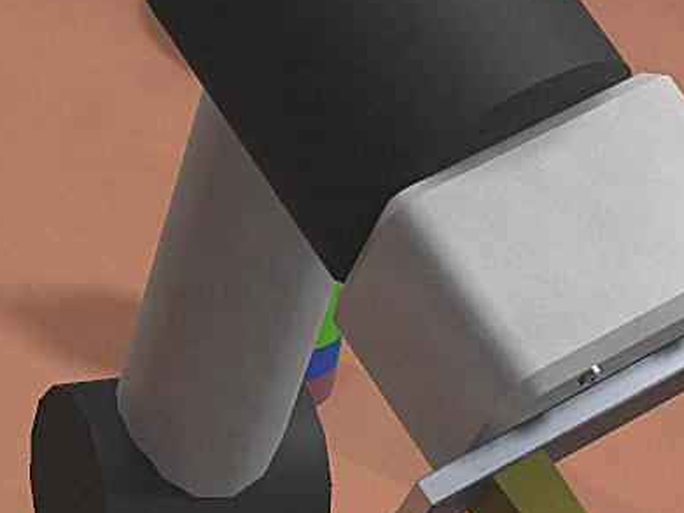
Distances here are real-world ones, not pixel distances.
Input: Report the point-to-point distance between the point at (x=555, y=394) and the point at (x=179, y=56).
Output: 89.6 cm
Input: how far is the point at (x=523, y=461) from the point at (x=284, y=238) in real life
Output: 22.8 cm
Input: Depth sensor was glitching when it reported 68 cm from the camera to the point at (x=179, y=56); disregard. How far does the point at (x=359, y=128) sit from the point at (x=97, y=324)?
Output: 66.5 cm
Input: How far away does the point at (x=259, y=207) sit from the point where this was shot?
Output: 77.3 cm
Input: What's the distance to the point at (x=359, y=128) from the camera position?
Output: 57 cm
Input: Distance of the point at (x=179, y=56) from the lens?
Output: 143.9 cm
